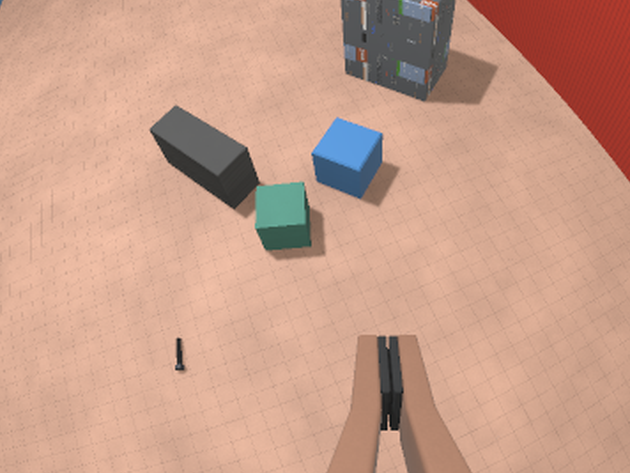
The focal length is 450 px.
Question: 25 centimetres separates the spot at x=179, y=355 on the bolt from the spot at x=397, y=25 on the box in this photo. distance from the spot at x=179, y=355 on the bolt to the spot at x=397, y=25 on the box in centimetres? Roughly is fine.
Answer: 25 centimetres.

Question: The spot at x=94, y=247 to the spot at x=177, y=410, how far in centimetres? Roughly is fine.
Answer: 13 centimetres.

